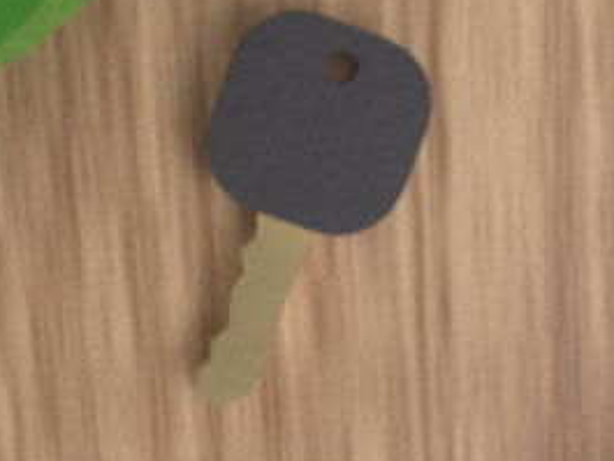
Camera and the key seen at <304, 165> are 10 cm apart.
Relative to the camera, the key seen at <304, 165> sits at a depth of 10 cm.
